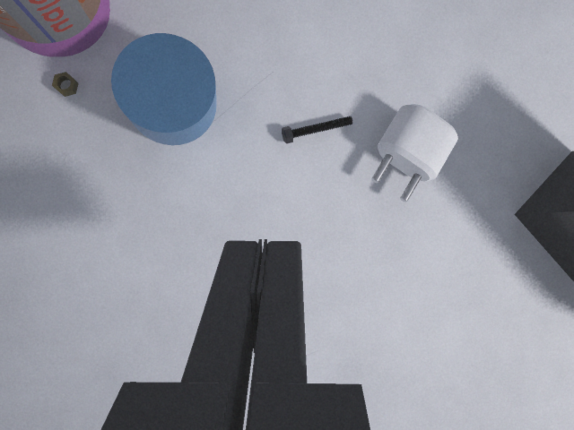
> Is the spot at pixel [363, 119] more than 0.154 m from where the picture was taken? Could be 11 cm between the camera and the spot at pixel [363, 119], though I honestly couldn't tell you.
yes
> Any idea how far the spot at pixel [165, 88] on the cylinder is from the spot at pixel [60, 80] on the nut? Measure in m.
0.06 m
